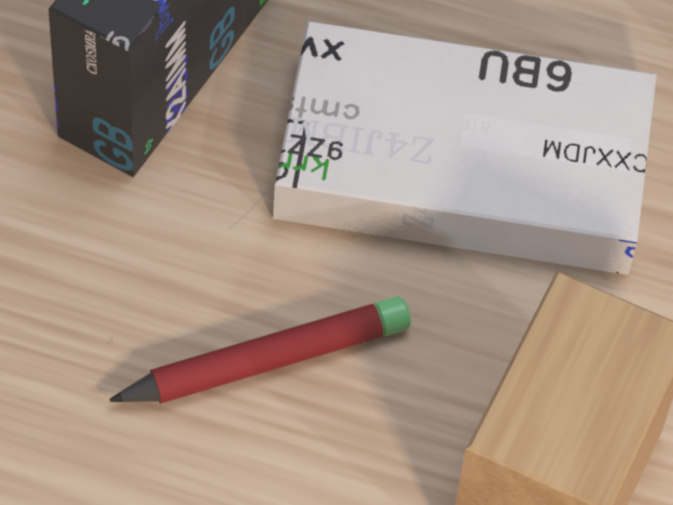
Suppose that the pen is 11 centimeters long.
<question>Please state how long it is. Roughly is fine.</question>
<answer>11 centimeters</answer>
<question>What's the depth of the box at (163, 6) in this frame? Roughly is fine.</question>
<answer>97 centimeters</answer>
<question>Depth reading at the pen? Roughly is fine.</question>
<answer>98 centimeters</answer>
